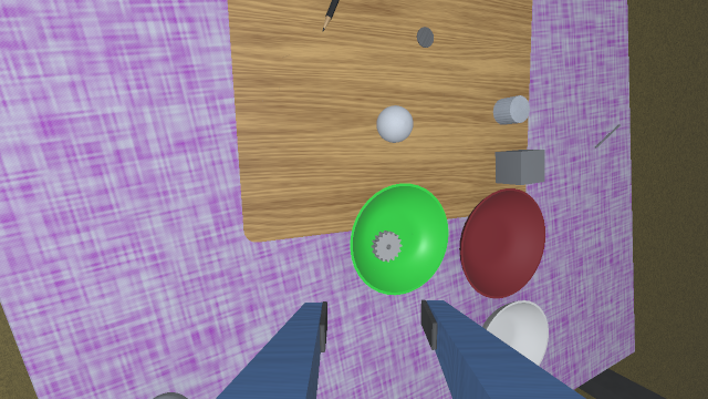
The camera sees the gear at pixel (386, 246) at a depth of 421 mm.
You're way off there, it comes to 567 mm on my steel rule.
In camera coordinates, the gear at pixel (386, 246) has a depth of 567 mm.
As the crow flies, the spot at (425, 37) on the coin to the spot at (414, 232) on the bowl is 308 mm.
